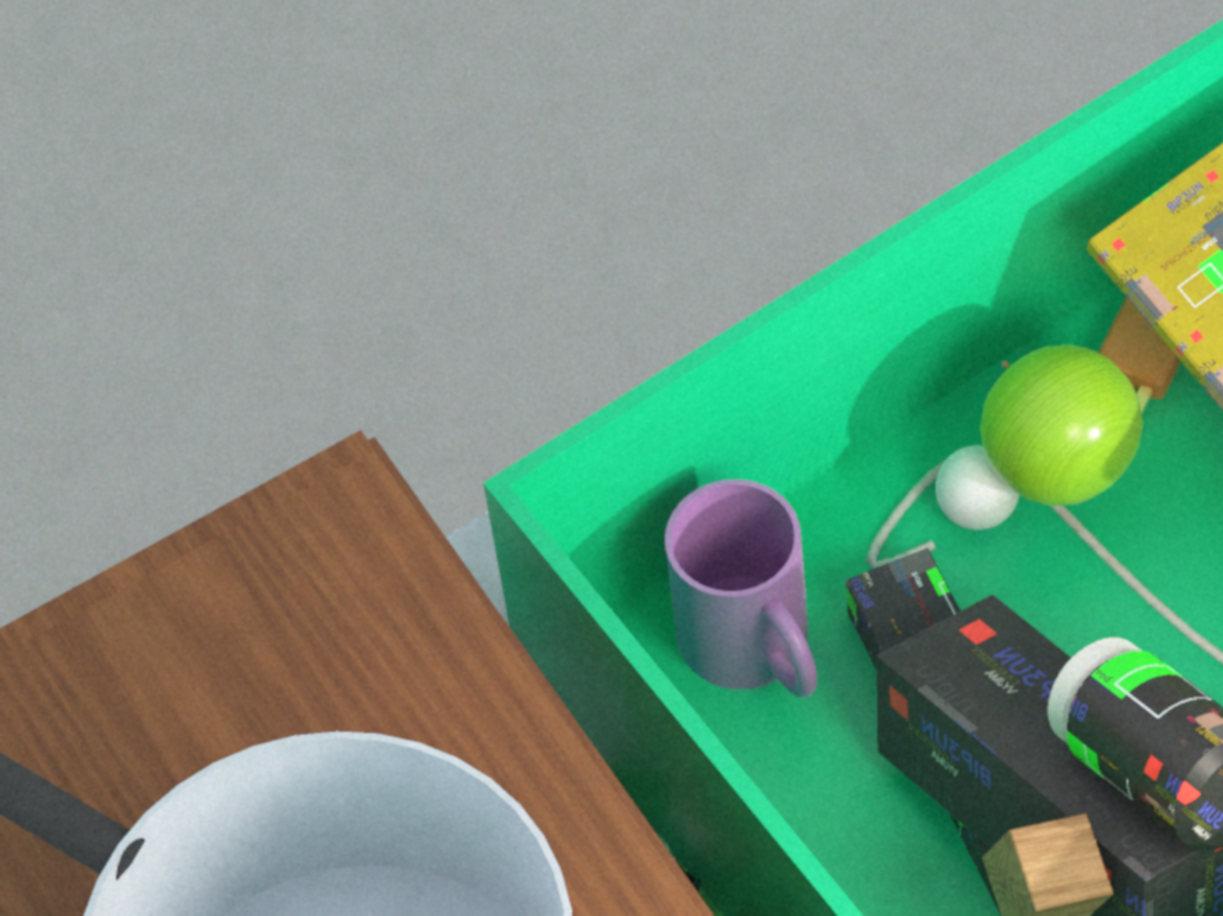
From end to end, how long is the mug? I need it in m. 0.11 m.
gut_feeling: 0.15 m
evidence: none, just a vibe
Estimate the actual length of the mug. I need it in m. 0.11 m.
